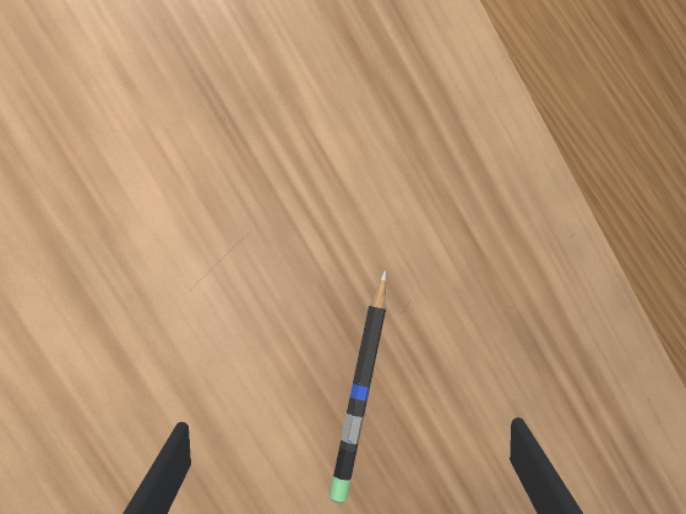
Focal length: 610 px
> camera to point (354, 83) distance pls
Point (354, 83) is at a depth of 243 millimetres.
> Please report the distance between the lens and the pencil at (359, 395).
The pencil at (359, 395) is at a depth of 235 millimetres.
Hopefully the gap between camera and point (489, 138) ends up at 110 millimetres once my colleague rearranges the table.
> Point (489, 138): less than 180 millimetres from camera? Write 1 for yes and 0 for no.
0
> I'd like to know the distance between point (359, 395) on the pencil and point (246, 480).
In the real scene, point (359, 395) on the pencil and point (246, 480) are separated by 53 millimetres, point to point.
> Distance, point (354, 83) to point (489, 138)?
The distance from point (354, 83) to point (489, 138) is 62 millimetres.
